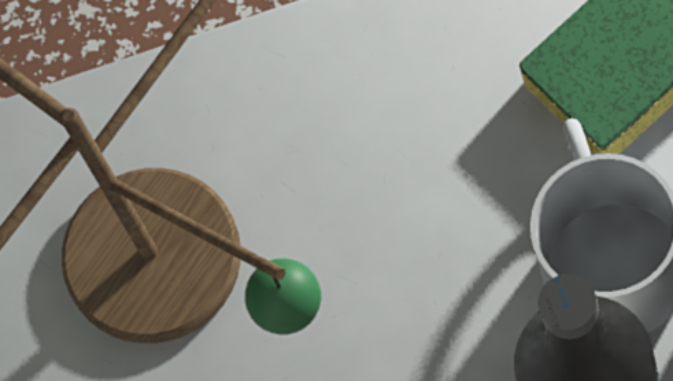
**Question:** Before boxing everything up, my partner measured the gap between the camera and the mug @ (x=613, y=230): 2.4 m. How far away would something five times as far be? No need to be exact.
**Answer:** 12 m.

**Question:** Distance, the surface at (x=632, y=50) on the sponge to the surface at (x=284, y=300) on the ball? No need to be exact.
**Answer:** 0.3 m.

